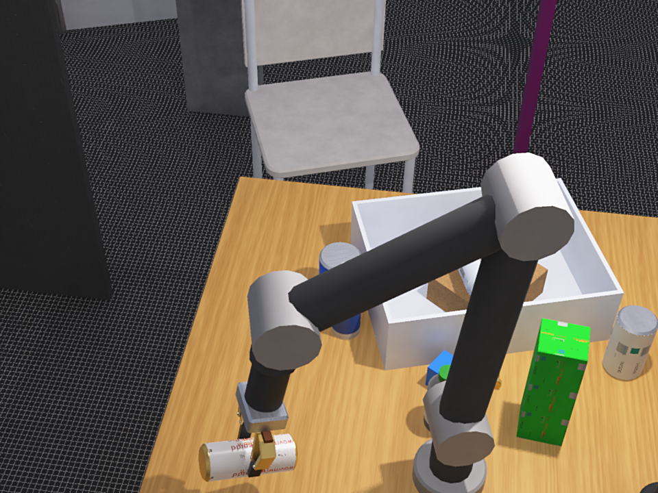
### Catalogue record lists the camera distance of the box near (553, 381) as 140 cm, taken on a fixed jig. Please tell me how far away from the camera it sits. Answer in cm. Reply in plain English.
Relative to the camera, the box near (553, 381) sits at a depth of 140 cm.

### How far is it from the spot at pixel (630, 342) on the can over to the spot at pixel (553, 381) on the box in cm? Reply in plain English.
The vector from the spot at pixel (630, 342) on the can to the spot at pixel (553, 381) on the box has a length of 20 cm.

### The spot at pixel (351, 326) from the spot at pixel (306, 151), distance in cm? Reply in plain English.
In the real scene, the spot at pixel (351, 326) and the spot at pixel (306, 151) are separated by 109 cm, point to point.

